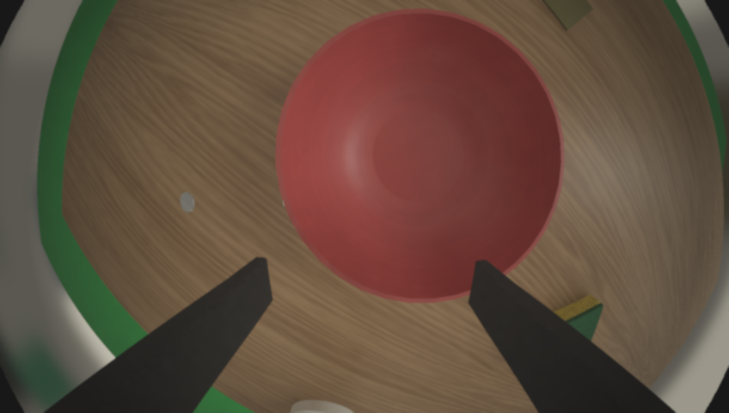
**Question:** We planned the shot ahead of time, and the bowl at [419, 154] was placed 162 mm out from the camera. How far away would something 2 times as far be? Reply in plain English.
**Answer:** That comes to 324 mm.

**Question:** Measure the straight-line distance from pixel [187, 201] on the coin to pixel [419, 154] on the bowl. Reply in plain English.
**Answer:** Straight line: 198 mm.

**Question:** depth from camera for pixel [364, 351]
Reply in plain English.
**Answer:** It's 207 mm away.

